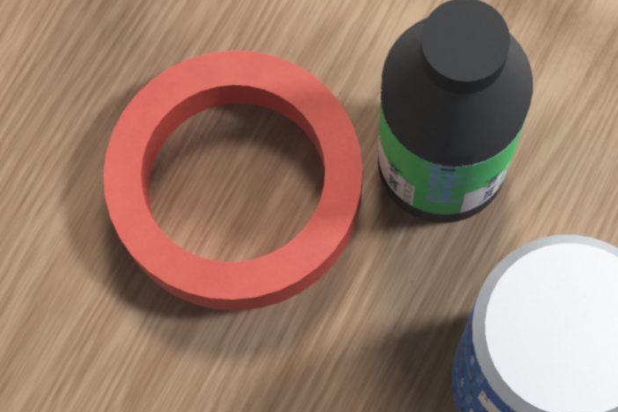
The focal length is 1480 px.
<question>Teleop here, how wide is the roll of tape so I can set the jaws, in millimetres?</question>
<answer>106 millimeters.</answer>
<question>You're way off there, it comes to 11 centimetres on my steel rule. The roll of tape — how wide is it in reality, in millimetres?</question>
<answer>110 millimeters.</answer>
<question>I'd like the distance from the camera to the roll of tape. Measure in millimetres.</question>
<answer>648 millimeters.</answer>
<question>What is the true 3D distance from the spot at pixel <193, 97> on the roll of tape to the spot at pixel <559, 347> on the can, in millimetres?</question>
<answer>218 millimeters.</answer>
